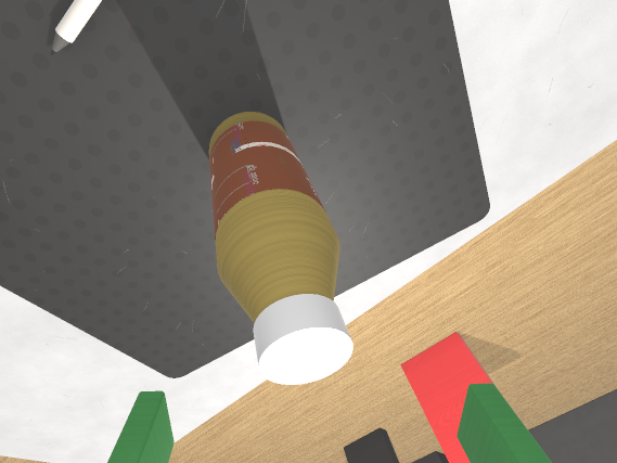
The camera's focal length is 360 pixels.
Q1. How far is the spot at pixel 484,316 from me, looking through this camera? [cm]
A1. 159.4 centimeters

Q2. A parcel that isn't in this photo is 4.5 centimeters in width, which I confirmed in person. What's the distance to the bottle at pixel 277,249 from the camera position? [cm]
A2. 12.1 centimeters

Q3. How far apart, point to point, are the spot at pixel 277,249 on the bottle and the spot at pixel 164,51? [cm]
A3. 12.9 centimeters

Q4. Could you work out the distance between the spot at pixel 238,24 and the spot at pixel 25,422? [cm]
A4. 42 centimeters

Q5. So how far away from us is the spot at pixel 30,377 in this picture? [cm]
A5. 30 centimeters

